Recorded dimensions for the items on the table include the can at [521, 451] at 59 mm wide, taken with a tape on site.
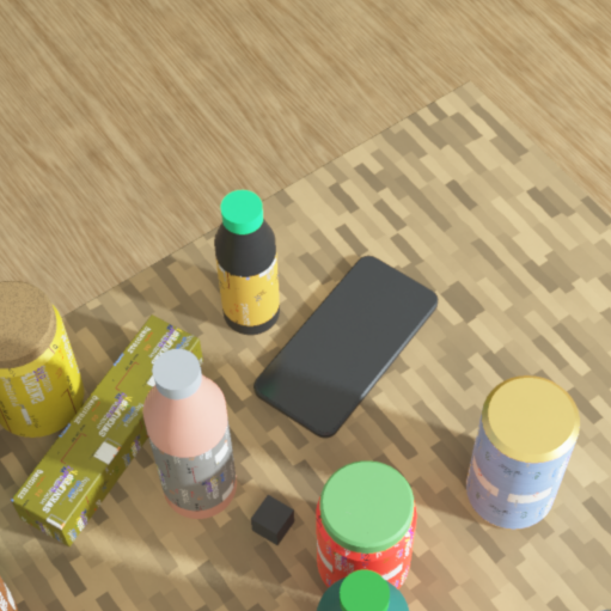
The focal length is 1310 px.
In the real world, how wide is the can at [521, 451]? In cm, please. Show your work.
Physical span ≈ 5.9 cm (from the question)
Answer: 5.9 cm
